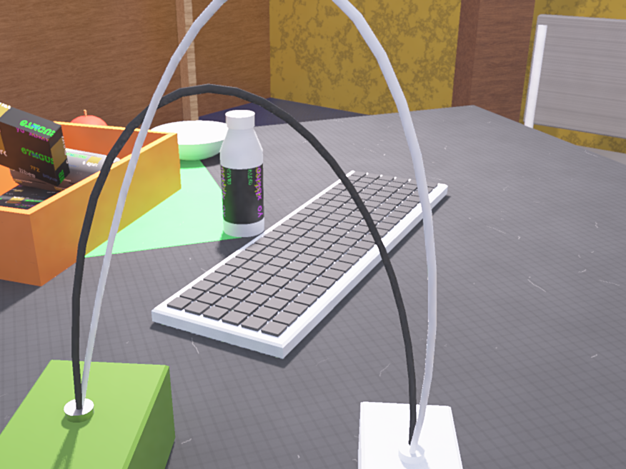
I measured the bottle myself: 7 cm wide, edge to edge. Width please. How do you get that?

Physical size ≈ 7.0 cm (given)
Answer: 7.0 cm
